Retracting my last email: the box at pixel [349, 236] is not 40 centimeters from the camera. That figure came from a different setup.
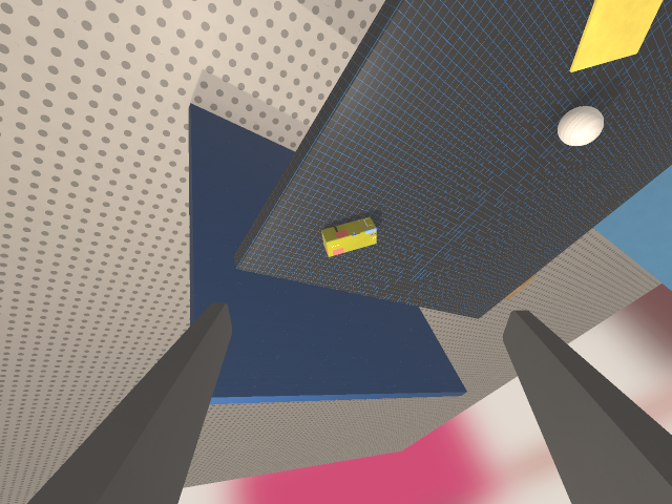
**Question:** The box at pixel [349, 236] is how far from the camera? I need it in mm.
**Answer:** 440 millimetres

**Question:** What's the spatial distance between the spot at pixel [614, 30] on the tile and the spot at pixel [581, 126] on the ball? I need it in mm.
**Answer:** 98 millimetres

